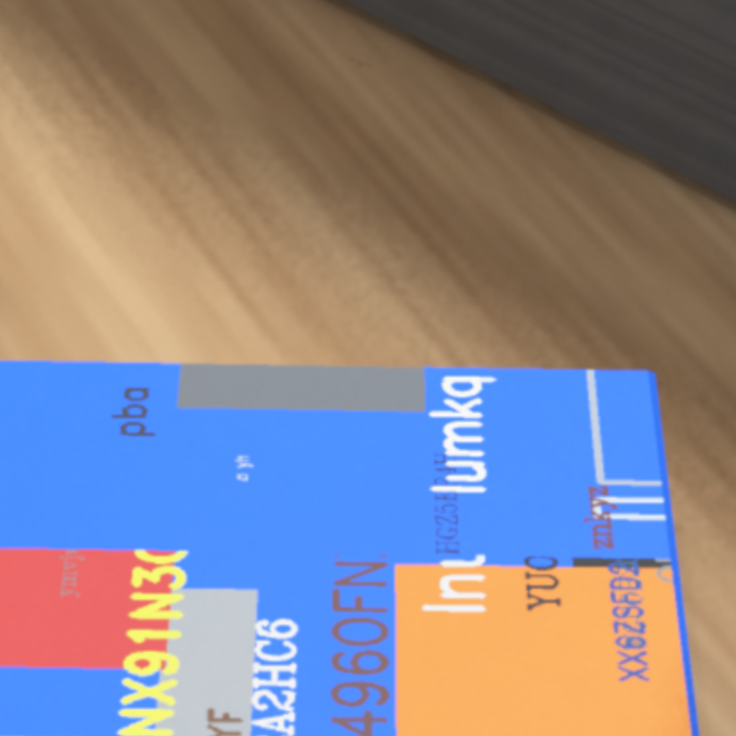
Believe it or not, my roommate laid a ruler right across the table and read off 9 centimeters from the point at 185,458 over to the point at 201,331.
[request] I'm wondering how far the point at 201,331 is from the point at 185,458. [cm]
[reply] Measured in 3D, the distance from the point at 185,458 to the point at 201,331 is 9 centimeters.
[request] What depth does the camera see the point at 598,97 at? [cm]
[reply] The camera sees the point at 598,97 at a depth of 50.5 centimeters.
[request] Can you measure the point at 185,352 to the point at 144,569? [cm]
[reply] The vector from the point at 185,352 to the point at 144,569 has a length of 10.5 centimeters.
